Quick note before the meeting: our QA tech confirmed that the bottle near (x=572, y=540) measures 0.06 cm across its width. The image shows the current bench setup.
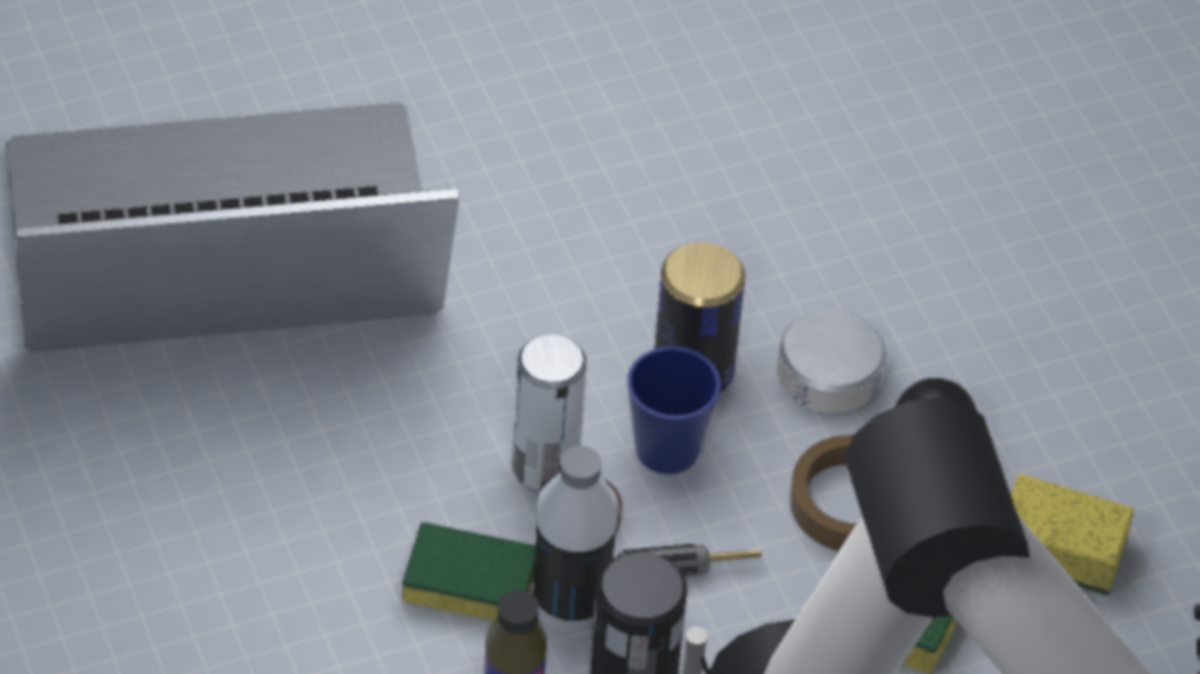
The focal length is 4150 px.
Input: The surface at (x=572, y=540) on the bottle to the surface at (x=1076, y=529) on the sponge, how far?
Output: Approximately 0.4 m.
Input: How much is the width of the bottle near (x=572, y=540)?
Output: That 0.06 cm doesn't fit this picture. I'd estimate 0.06 m.
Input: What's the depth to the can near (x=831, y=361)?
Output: Approximately 3.28 m.
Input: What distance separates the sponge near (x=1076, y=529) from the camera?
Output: Approximately 3.16 m.
